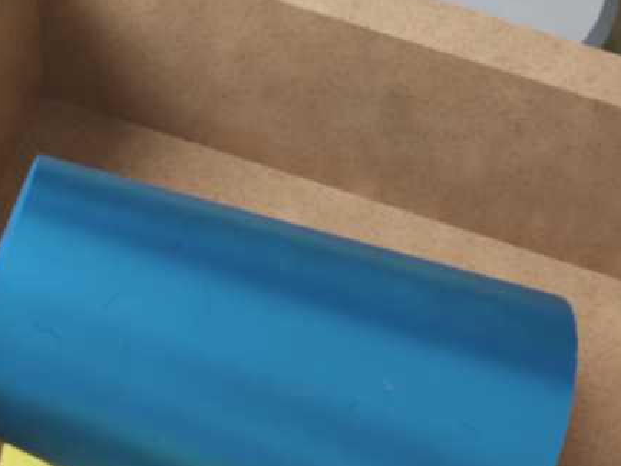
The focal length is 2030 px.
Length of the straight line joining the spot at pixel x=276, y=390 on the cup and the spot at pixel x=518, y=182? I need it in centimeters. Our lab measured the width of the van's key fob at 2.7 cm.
Approx. 14.5 cm
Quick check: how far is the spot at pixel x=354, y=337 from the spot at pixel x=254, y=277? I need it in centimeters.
Approx. 2.2 cm
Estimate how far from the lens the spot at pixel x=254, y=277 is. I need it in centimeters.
Approx. 37.9 cm
